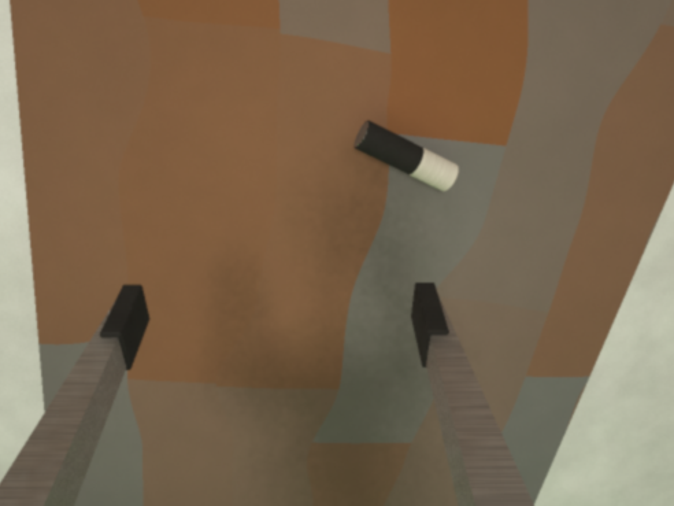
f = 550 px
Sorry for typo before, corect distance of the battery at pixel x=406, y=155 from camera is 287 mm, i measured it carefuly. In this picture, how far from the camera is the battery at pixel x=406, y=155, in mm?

287 mm

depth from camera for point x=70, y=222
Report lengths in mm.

295 mm

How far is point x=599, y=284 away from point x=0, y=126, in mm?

361 mm

